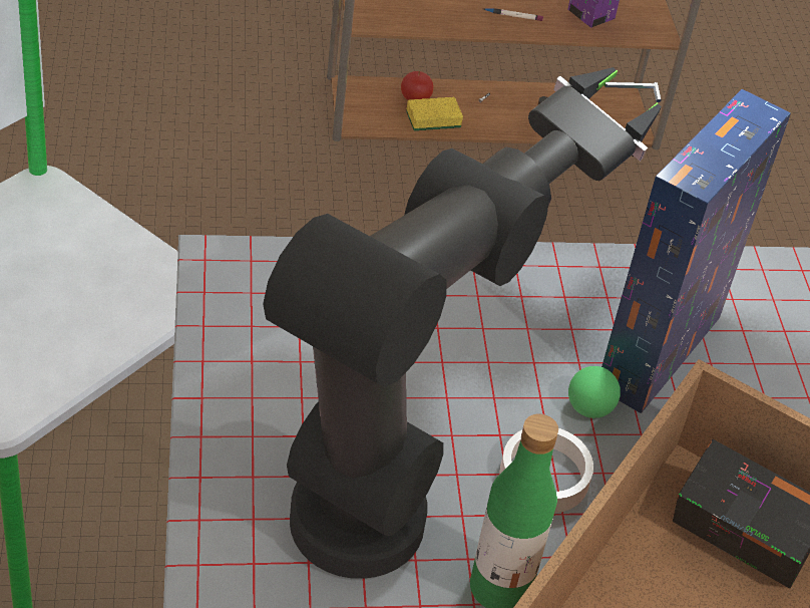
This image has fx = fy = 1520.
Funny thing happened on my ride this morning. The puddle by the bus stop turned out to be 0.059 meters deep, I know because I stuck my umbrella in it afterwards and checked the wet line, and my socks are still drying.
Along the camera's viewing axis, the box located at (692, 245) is 1.46 meters out.
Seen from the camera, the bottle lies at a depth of 1.32 meters.
